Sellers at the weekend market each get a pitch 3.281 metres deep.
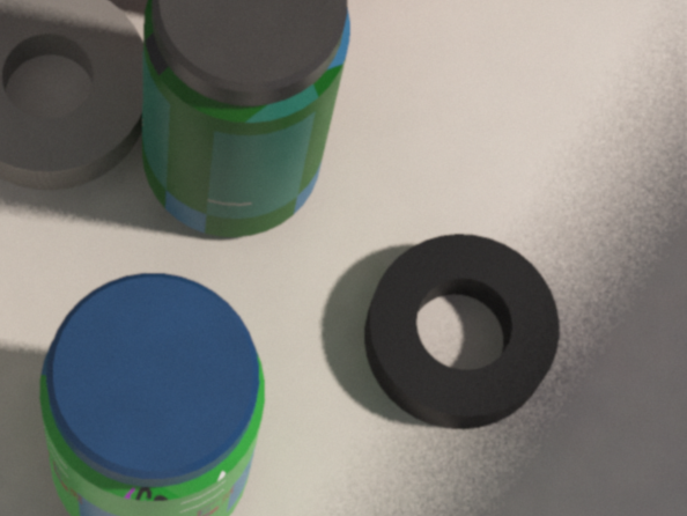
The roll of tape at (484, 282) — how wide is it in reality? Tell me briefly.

Approximately 0.063 metres.

